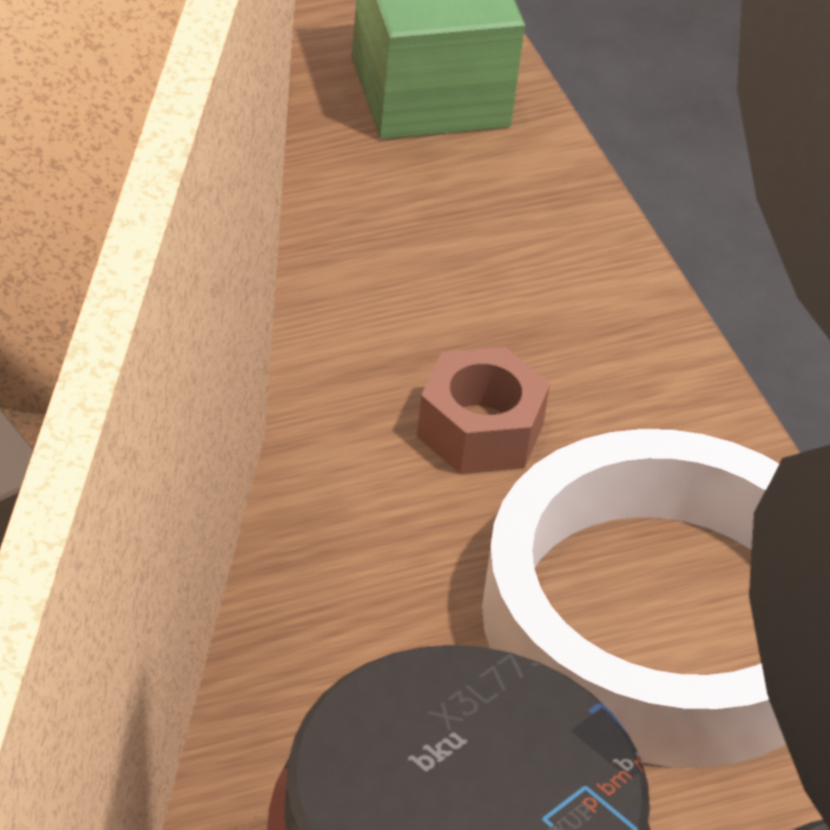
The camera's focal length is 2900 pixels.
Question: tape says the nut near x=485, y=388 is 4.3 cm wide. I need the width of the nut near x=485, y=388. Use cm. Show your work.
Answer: Physical size ≈ 4.3 cm (given)
So the width is 4.3 cm.
